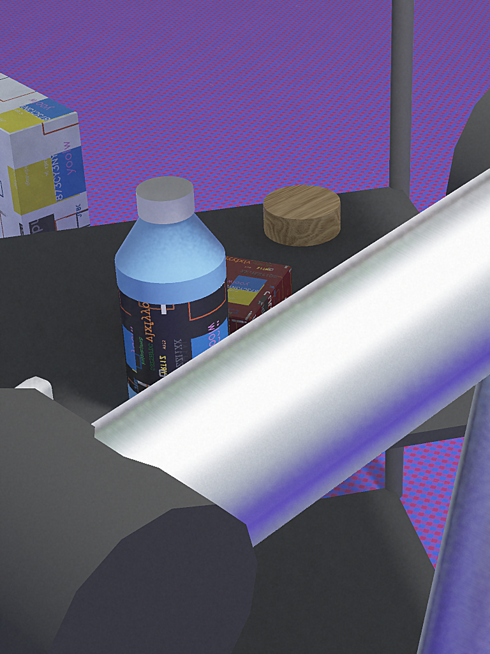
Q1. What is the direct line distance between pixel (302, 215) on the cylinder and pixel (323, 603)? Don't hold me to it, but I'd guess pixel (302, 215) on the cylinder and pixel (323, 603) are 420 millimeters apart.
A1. Around 305 millimeters, point to point.

